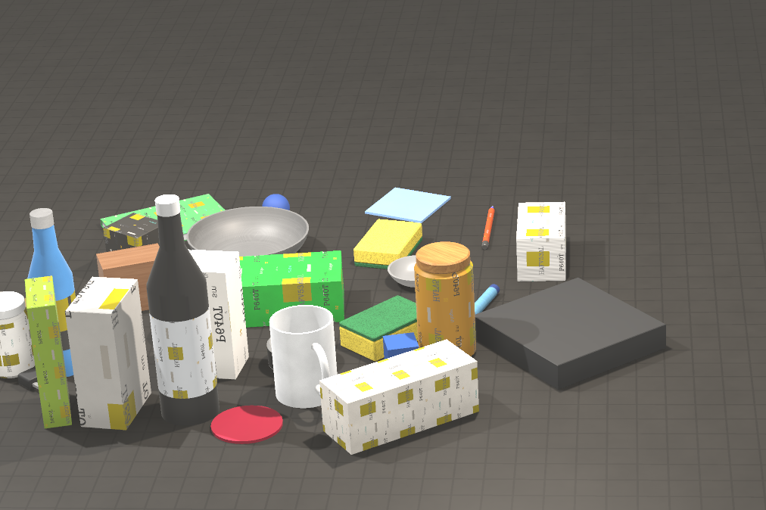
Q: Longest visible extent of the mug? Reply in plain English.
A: The longest visible dimension of the mug is 0.14 metres.
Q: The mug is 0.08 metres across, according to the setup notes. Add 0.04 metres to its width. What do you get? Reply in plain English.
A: It works out to 0.12 metres.
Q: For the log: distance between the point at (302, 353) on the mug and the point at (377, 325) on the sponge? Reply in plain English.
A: In the real scene, the point at (302, 353) on the mug and the point at (377, 325) on the sponge are separated by 0.18 metres, point to point.
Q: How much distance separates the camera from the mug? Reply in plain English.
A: Relative to the camera, the mug sits at a depth of 2.73 metres.
